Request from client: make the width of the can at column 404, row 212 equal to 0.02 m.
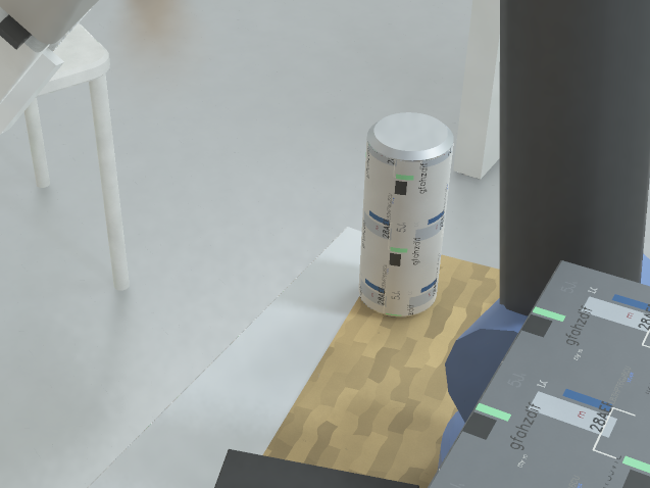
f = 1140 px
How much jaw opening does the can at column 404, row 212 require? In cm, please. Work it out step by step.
Distance from the camera ≈ 72.9 cm
Edges: (363, 212), (444, 217)
Size in pixels = √((444 - 363)² + (217 - 212)²) = 81 px
Physical size = distance from the camera × size in pixels / focal length = 72.9 × 81 / 1140 = 5.2 cm
